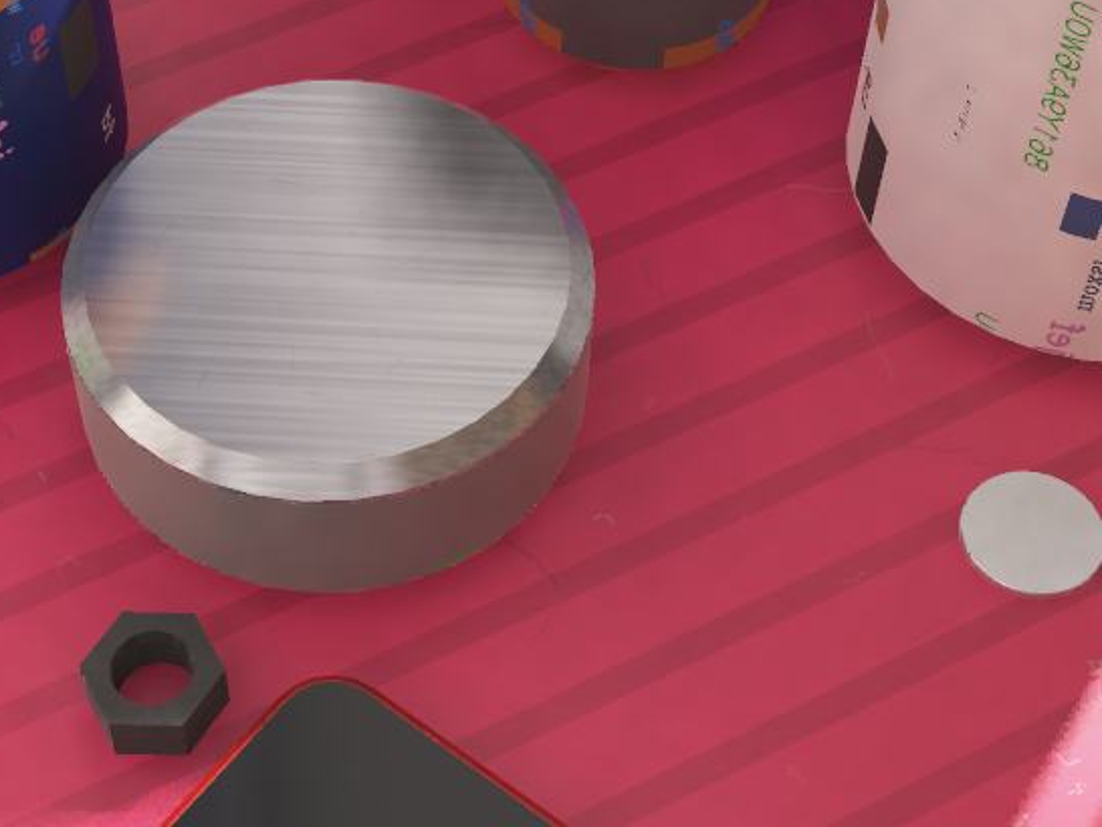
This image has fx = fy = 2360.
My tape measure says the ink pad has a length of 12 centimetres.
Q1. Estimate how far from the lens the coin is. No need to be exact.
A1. About 38 centimetres

